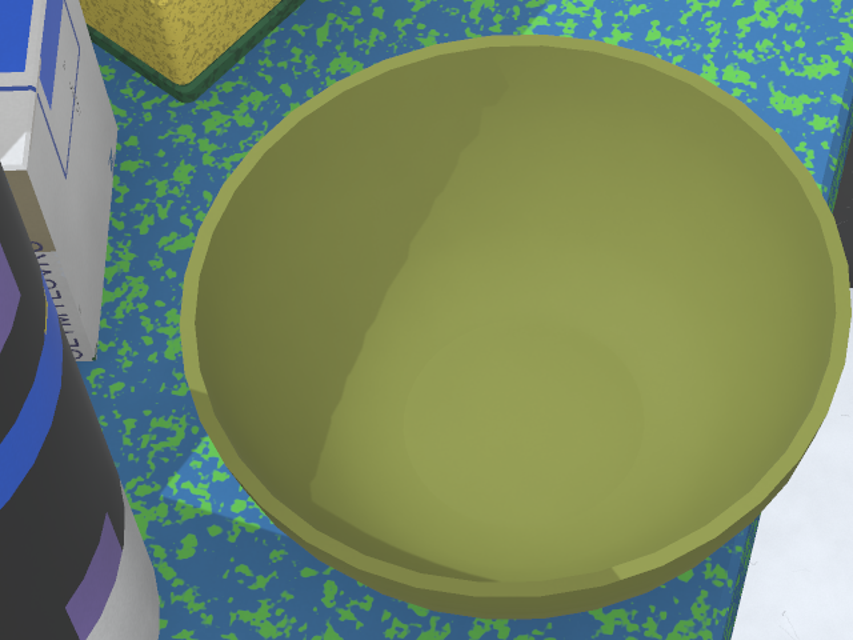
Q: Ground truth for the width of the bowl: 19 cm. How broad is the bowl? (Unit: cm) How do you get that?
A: True size ~ 19.0 cm (given)
No estimate is needed, so the answer is 19.0 cm.
